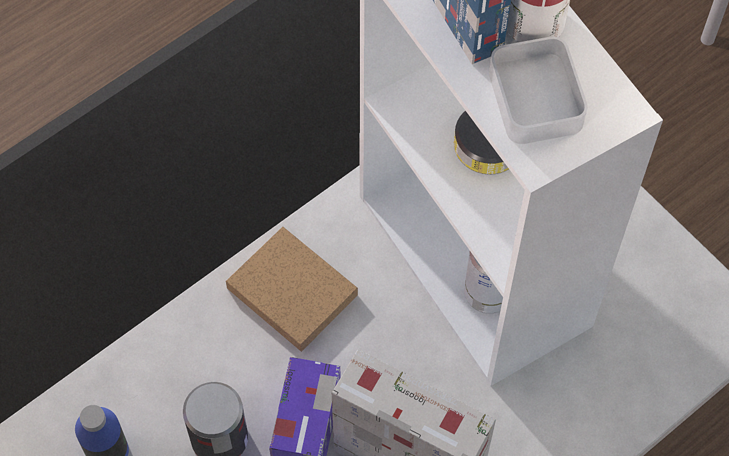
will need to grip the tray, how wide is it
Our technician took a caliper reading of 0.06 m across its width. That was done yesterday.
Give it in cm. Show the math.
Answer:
Actual span ~ 6.0 cm (given)
There's nothing to calculate: the width is 6.0 cm.
